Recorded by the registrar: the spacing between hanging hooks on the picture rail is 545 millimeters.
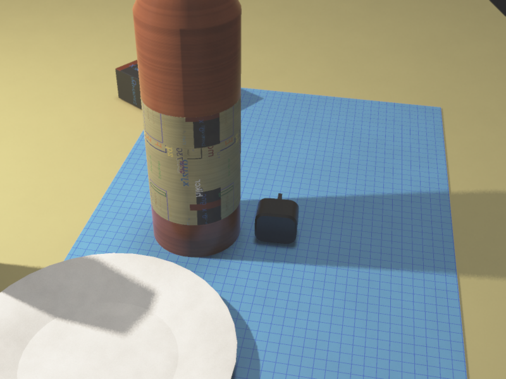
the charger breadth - 41 millimeters.
